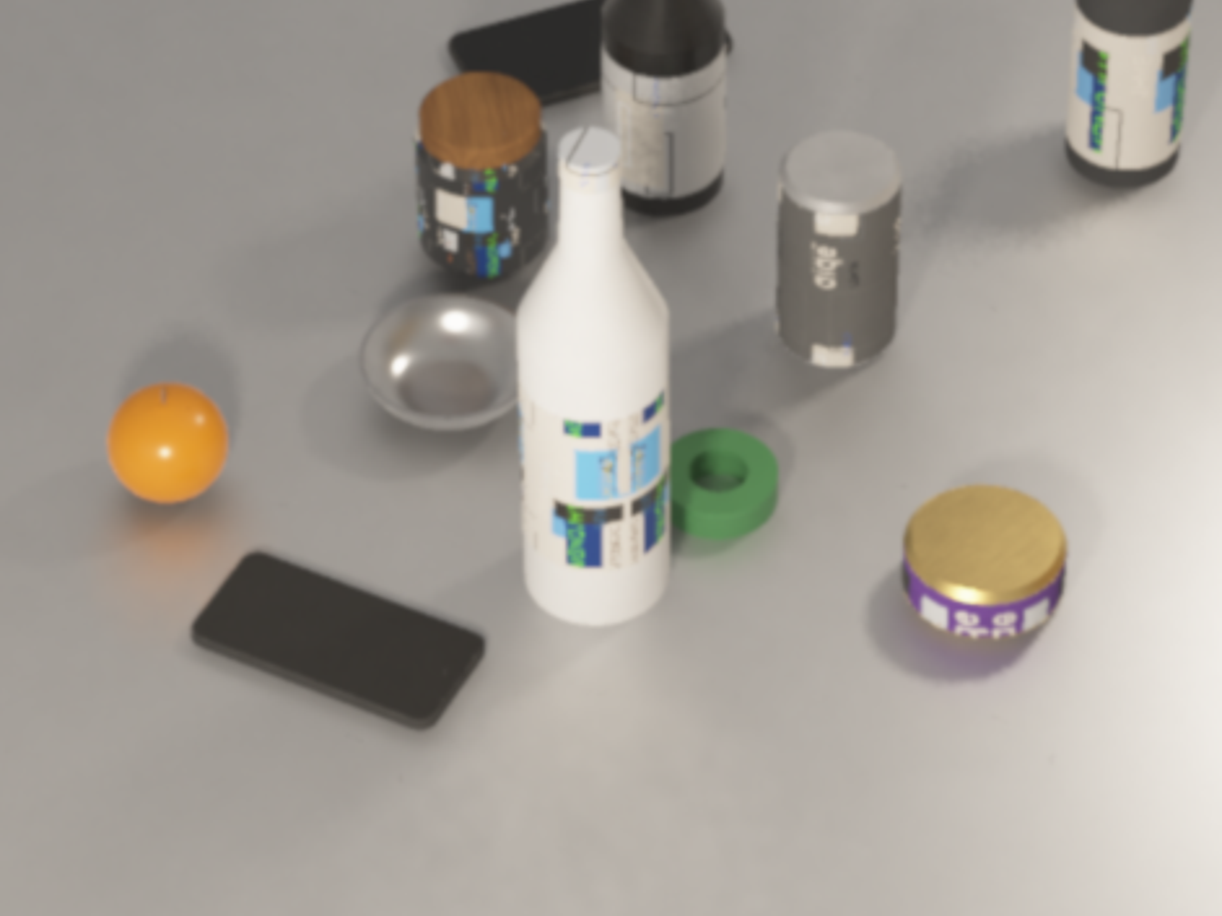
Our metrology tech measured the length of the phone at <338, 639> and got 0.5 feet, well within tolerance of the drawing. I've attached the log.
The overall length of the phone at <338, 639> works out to 0.5 feet.
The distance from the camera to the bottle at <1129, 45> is 10 feet.
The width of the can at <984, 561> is 0.3 feet.
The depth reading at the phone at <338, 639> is 9.4 feet.
